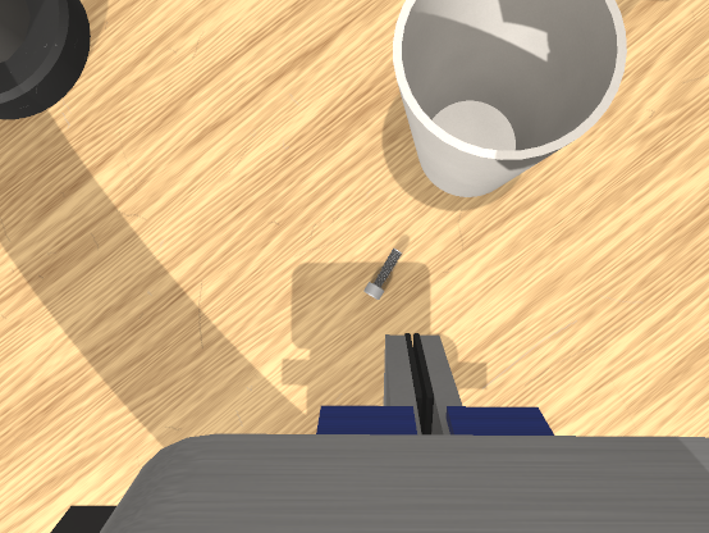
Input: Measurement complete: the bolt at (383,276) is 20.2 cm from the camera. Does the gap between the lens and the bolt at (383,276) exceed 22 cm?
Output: no
